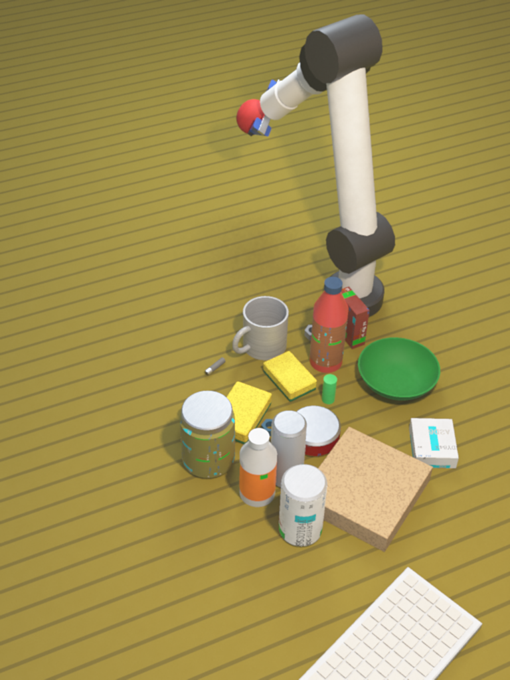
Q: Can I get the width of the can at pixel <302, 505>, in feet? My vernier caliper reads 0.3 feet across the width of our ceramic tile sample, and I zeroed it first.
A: 0.2
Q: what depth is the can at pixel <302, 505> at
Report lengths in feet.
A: 4.5
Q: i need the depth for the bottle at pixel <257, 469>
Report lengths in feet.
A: 4.7
